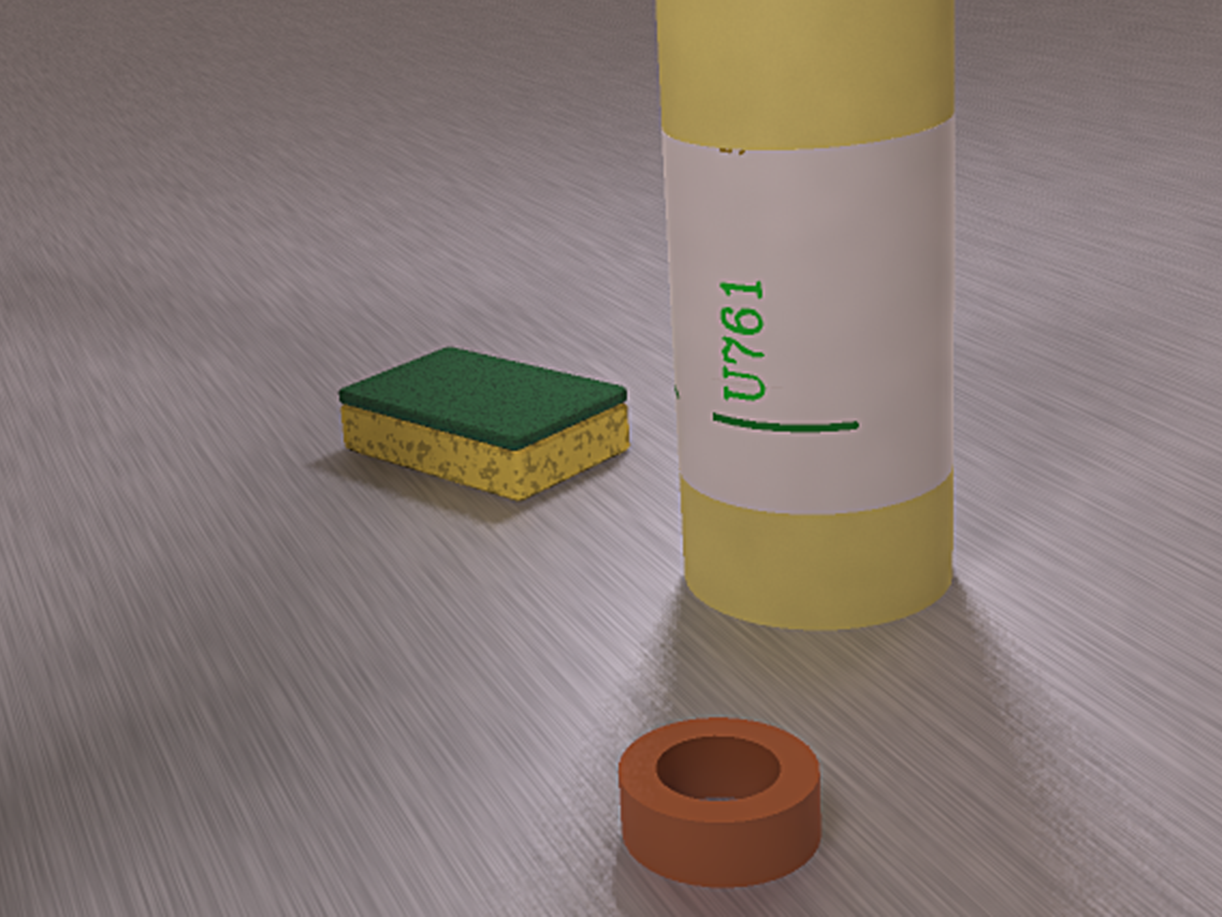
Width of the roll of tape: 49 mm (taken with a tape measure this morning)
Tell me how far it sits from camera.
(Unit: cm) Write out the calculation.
Actual span = 4.9 cm (from the question)
Endpoints: (621, 802), (819, 802)
Apparent span = 819 − 621 = 198 px
Focal length ≈ 1860 px
Distance = focal length × actual span ÷ apparent span = 1860 × 4.9 ÷ 198 = 46.0 cm
